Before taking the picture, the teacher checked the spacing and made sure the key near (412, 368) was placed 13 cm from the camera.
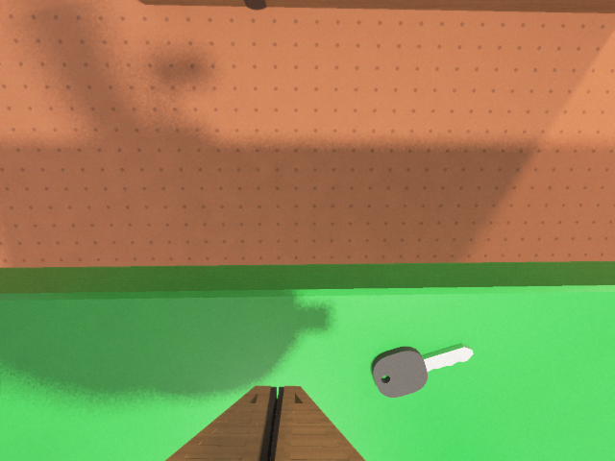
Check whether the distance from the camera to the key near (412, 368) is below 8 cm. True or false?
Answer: false
